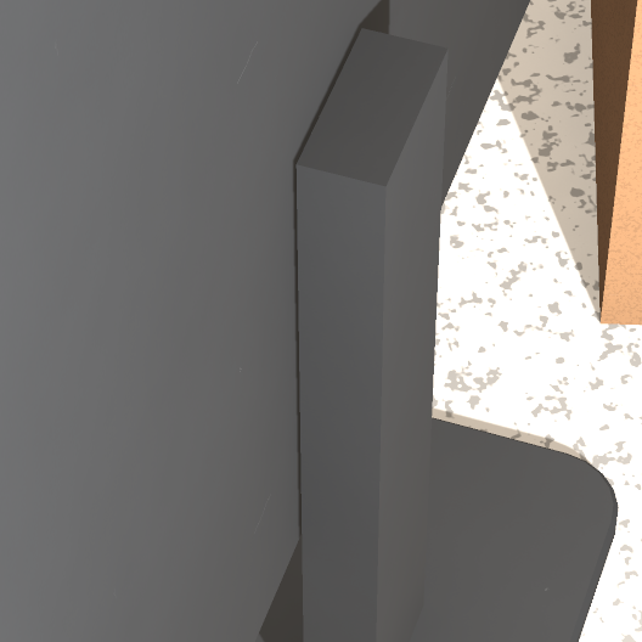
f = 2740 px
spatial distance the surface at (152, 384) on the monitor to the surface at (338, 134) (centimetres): 11.5
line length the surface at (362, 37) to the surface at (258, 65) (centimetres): 9.3
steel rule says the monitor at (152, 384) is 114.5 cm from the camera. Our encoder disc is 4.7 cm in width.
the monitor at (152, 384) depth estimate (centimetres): 114.5
